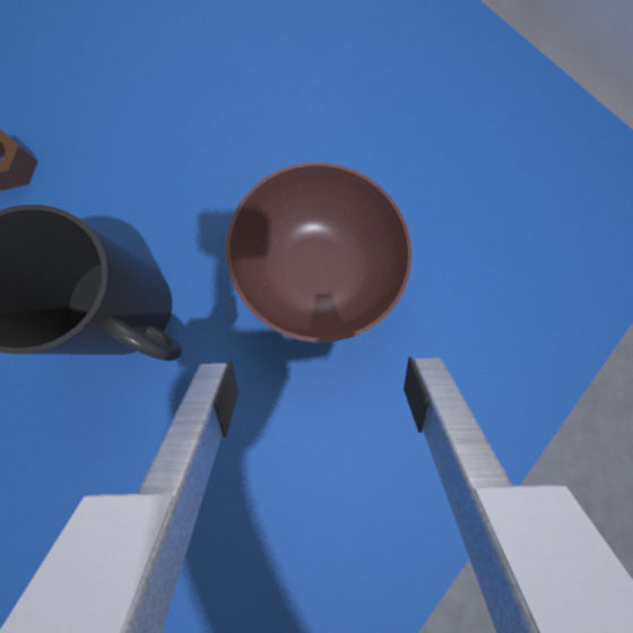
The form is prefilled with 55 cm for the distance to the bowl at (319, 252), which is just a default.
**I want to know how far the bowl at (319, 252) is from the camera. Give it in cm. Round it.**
28 cm

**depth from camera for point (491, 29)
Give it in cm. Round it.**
33 cm

